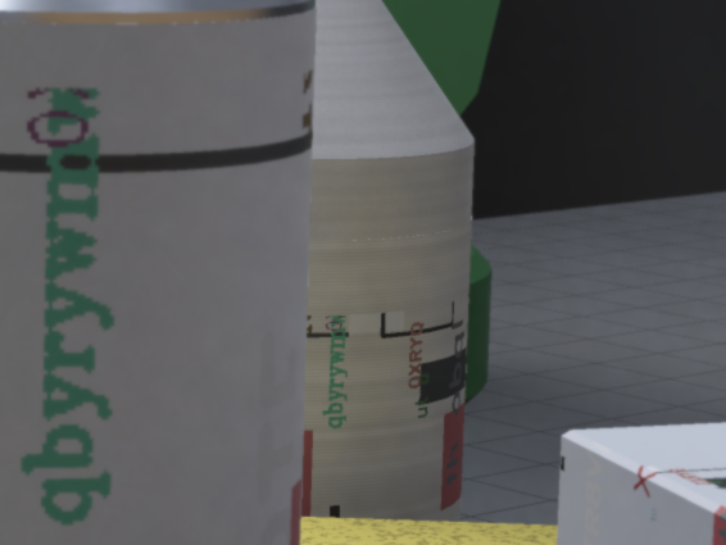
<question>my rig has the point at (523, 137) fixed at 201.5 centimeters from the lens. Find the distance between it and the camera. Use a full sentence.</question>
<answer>The depth of the point at (523, 137) is 201.5 centimeters.</answer>
